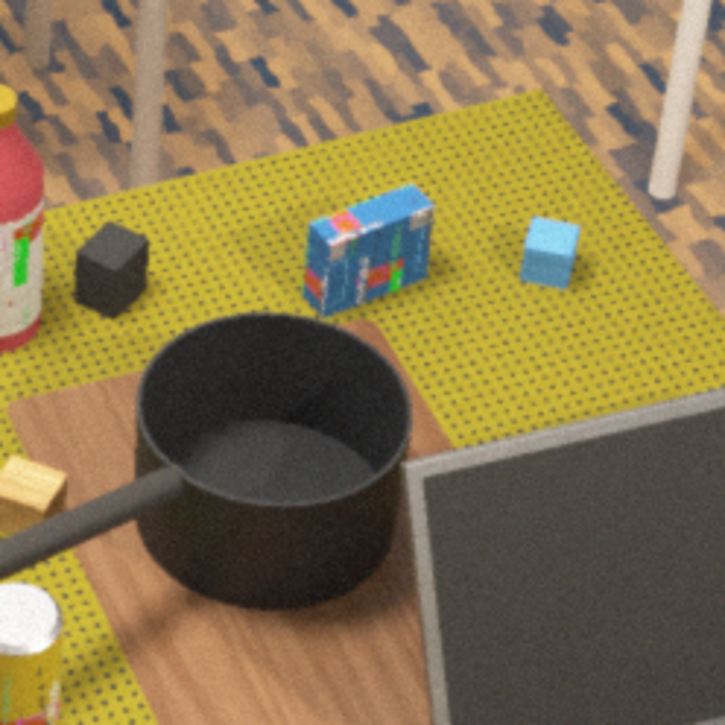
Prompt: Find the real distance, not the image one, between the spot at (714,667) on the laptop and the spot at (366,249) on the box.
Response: 0.4 meters

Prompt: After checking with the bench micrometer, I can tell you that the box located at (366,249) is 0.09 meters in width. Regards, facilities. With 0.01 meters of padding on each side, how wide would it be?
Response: 0.11 meters

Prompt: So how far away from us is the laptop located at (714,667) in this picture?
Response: 1.9 meters

